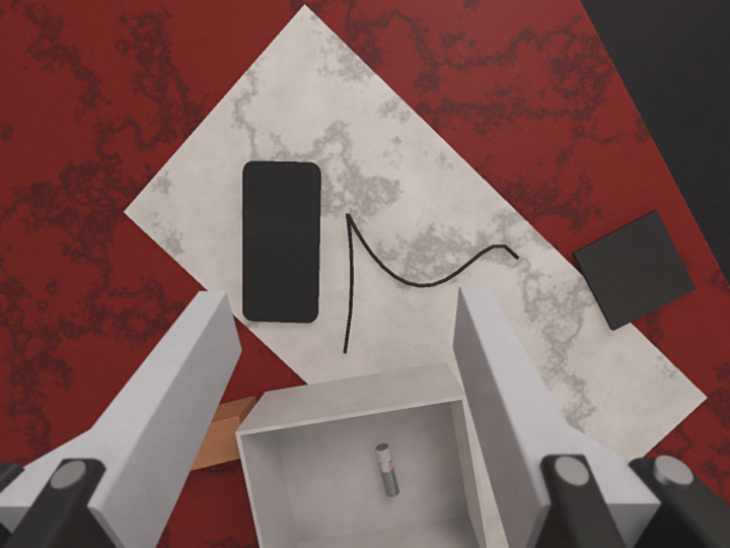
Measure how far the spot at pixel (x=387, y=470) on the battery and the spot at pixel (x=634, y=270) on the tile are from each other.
Roughly 312 mm.
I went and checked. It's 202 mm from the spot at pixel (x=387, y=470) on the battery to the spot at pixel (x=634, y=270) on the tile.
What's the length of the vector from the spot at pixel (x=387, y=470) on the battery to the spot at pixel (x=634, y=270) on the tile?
202 mm.
